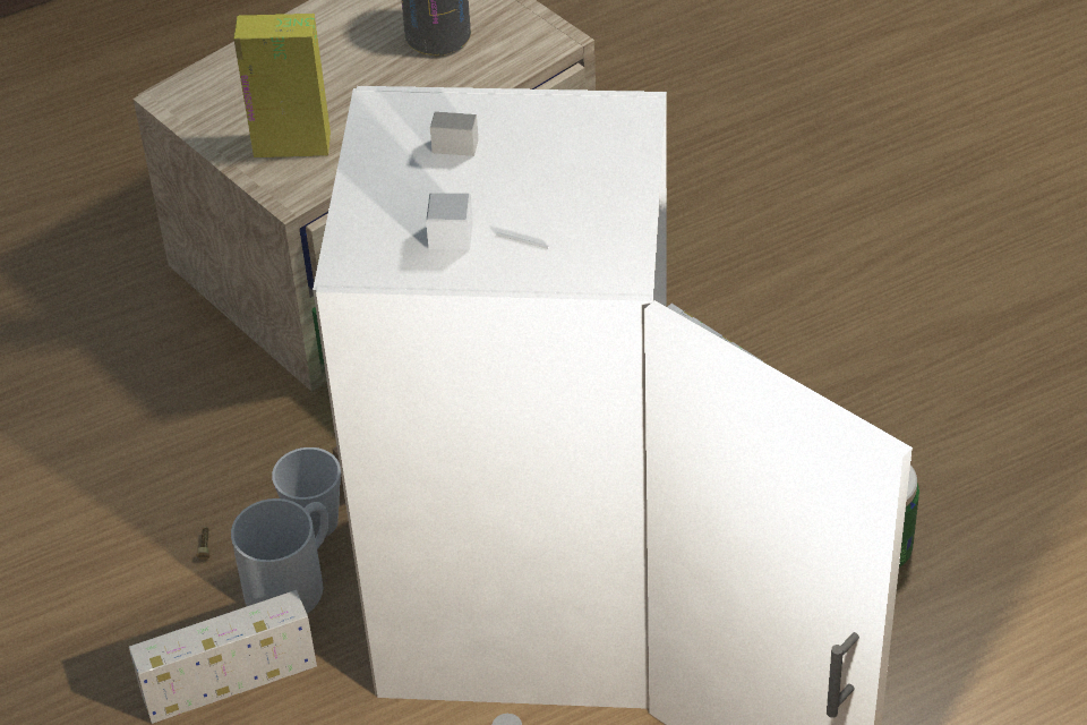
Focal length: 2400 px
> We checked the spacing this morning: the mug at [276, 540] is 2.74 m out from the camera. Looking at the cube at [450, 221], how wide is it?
0.04 m
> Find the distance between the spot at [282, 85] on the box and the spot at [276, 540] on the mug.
0.52 m
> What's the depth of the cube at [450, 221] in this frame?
2.18 m
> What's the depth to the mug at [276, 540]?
2.74 m
